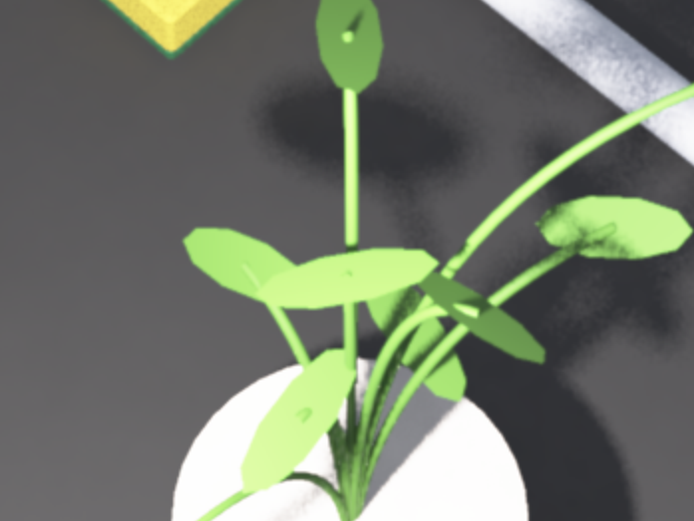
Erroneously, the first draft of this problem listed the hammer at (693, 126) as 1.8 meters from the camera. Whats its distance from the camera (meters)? 2.1 meters.
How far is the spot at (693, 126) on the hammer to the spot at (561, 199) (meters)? 0.06 meters.
